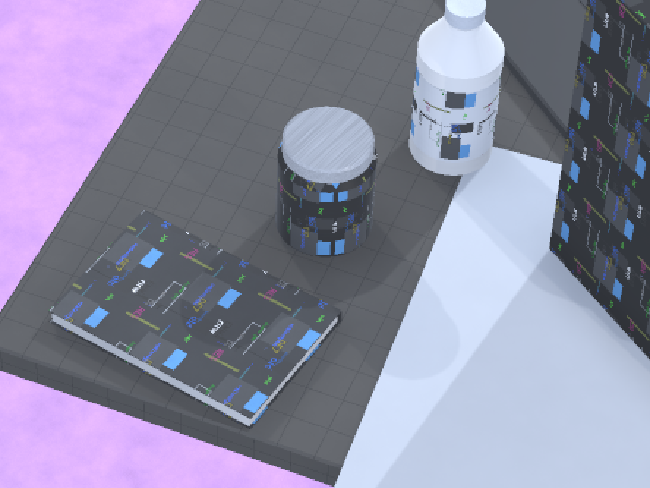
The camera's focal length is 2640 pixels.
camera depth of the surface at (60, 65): 3.1 m
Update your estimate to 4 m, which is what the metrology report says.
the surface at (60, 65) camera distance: 4 m
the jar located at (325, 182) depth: 2.5 m
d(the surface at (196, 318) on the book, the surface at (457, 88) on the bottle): 0.3 m
